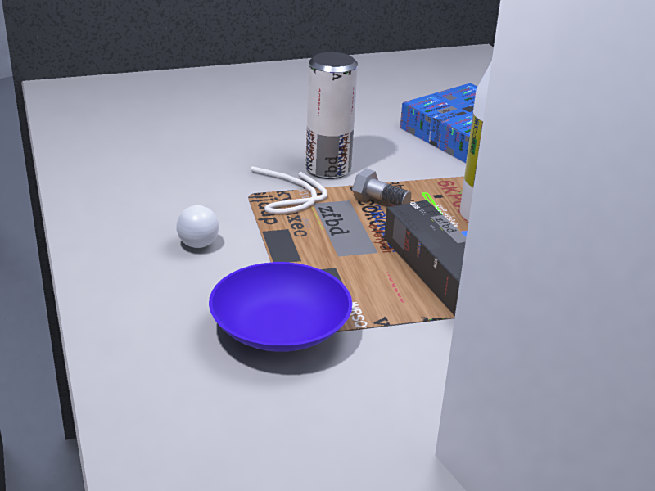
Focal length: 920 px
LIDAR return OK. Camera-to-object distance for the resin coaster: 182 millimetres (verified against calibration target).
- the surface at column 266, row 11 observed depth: 1312 millimetres.
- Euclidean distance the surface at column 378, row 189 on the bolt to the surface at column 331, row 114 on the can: 98 millimetres.
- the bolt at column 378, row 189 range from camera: 986 millimetres.
